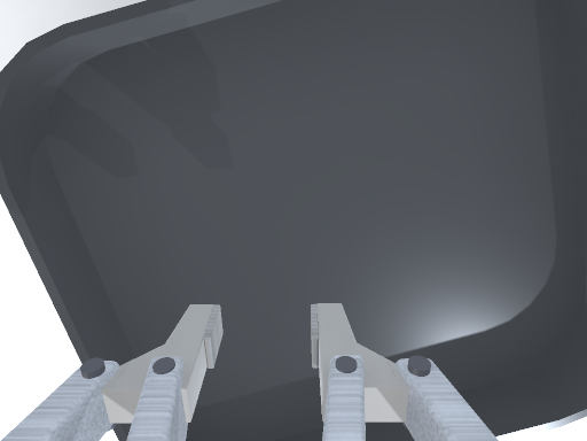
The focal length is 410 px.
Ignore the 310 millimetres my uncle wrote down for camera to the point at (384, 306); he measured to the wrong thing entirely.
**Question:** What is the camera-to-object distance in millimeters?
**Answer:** 160

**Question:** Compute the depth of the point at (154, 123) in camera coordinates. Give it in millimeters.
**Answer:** 137

